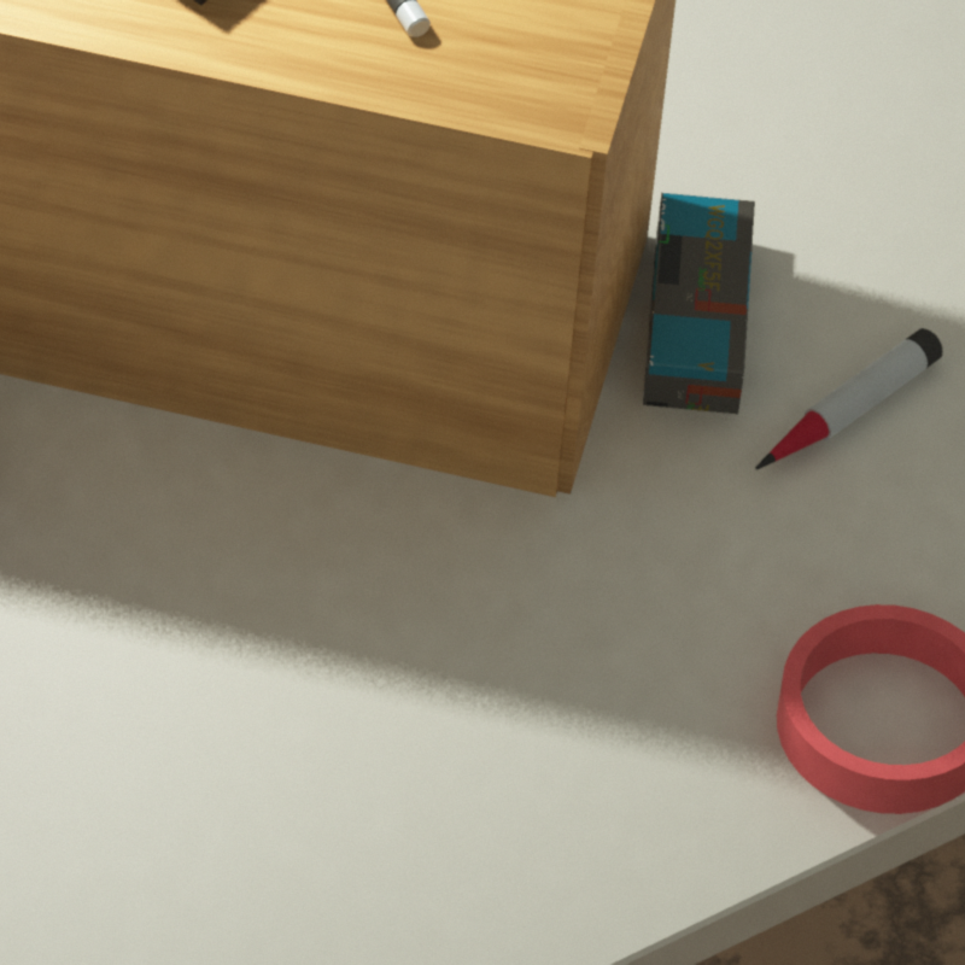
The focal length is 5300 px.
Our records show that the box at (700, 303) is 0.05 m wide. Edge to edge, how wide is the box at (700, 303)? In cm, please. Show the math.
True span: about 5.0 cm (from the question)
No estimate is needed, so the answer is 5.0 cm.
